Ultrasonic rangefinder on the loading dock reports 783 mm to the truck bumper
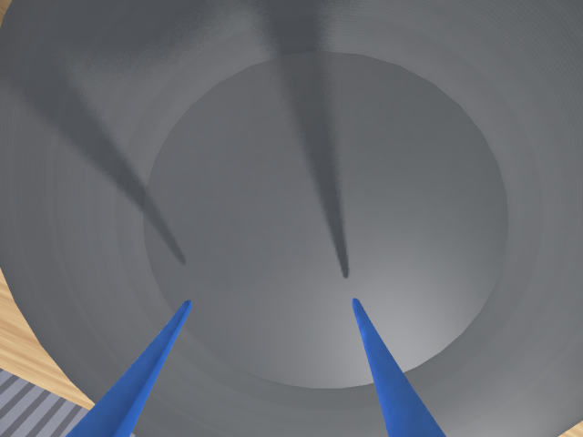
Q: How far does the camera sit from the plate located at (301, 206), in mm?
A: 123 mm.
